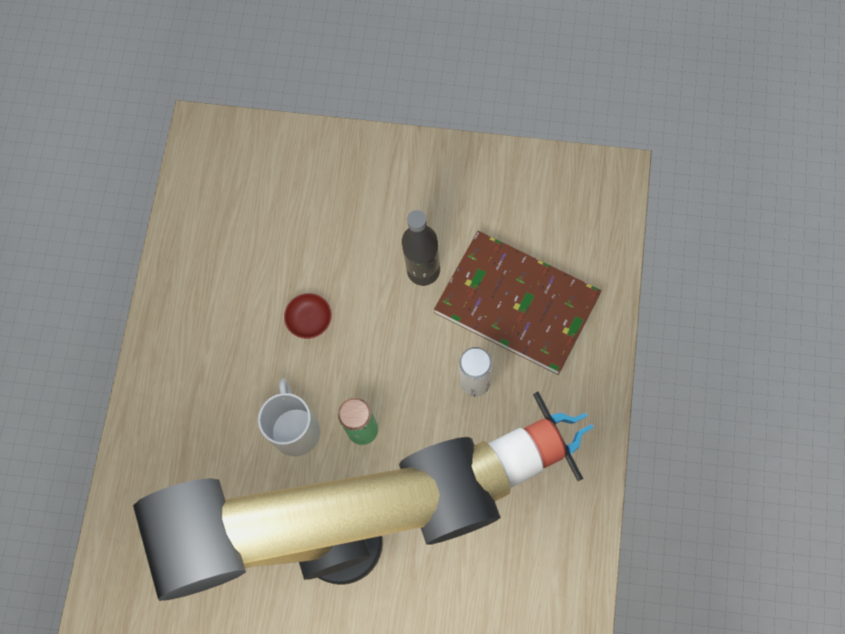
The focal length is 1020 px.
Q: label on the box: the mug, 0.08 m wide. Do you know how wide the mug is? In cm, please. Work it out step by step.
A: Actual size ≈ 8.0 cm (your figure)
There's nothing to calculate: the width is 8.0 cm.
